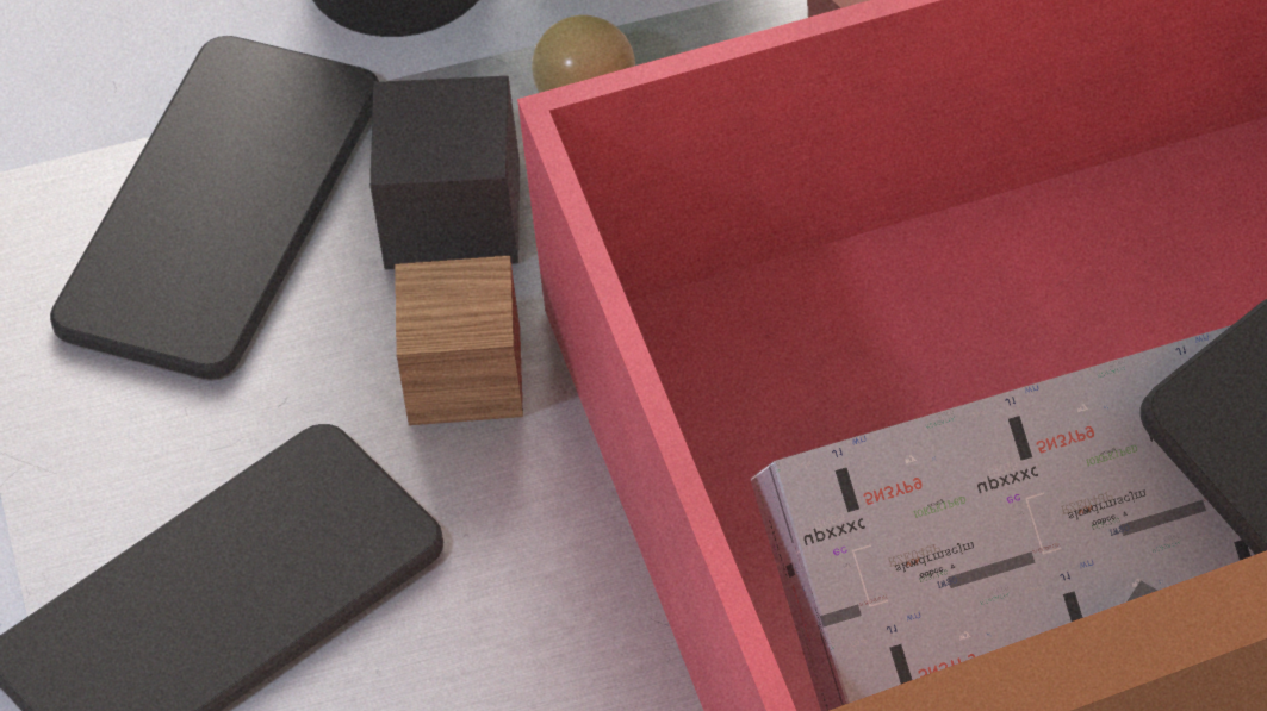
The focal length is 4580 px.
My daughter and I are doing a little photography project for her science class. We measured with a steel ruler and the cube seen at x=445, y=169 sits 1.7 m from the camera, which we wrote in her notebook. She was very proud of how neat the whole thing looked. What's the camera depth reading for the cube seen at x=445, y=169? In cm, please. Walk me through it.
Distance from the camera = 170.0 cm (your figure)
So the depth is 170.0 cm.
